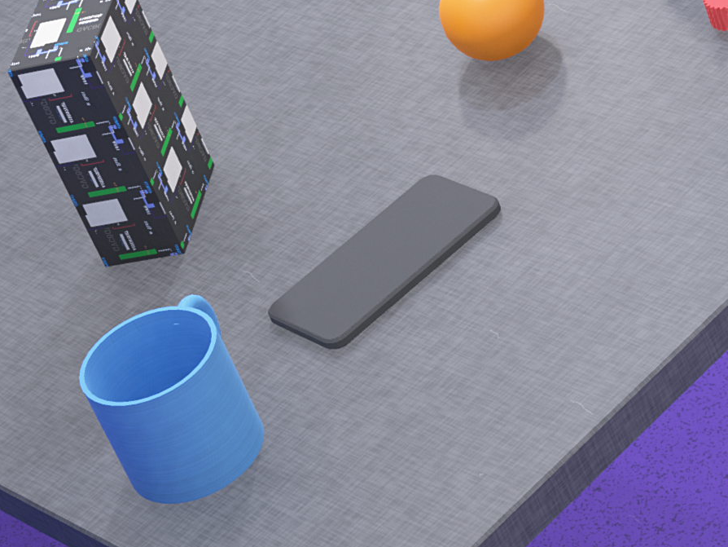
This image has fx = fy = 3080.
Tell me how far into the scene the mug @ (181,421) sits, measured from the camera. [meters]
1.8 metres.

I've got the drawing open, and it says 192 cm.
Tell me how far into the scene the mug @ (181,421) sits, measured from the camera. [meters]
1.92 metres.

